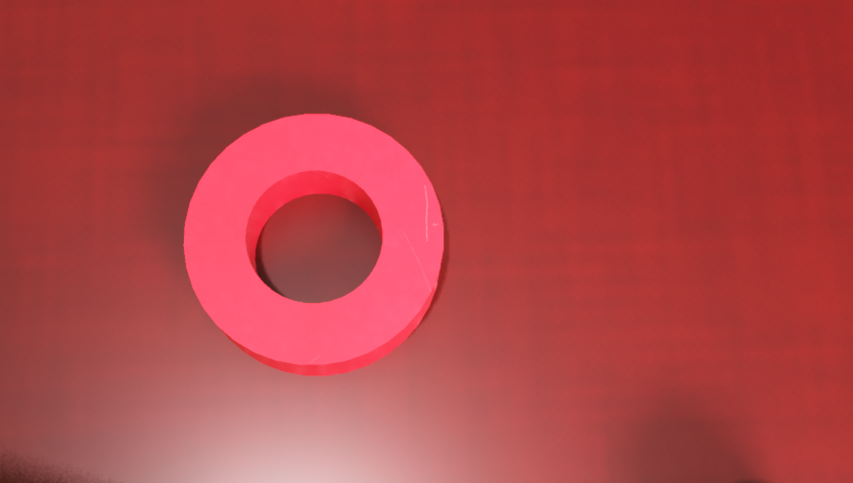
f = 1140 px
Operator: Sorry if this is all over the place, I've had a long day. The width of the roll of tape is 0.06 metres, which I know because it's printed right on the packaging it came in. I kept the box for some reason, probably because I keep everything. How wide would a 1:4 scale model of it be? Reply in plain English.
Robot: That comes to 0.015 metres.
